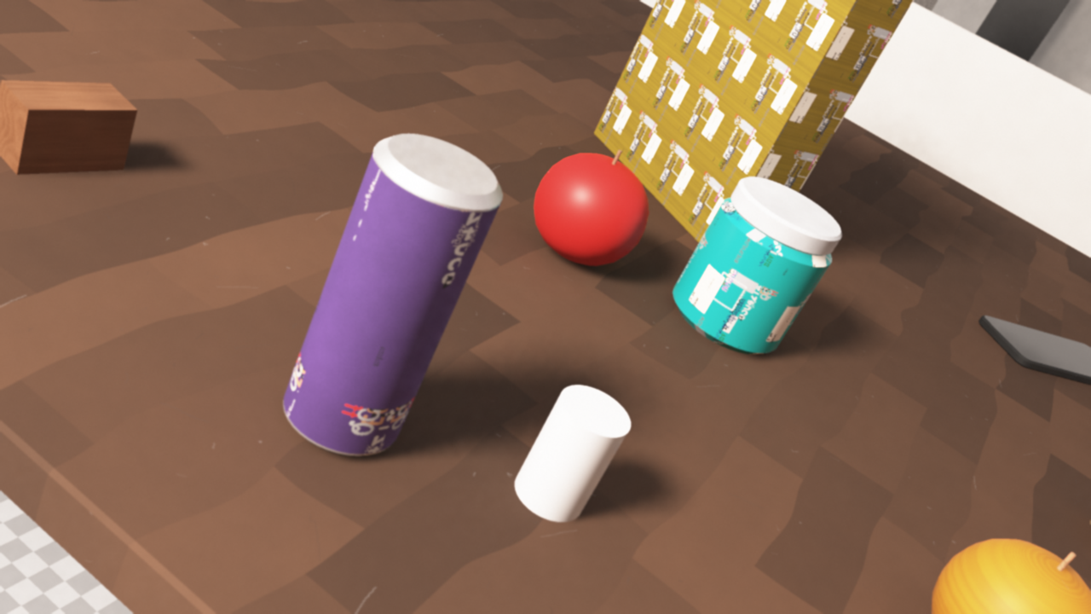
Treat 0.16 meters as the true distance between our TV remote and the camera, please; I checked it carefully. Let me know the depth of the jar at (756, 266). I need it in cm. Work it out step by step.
True size ≈ 7.9 cm
Opposite edges: (702, 236), (808, 297)
Apparent size = √((808 - 702)² + (297 - 236)²) = 122 px
Focal length ≈ 1000 px
Distance = focal length × true size / apparent size = 1000 × 7.9 / 122 = 64.8 cm
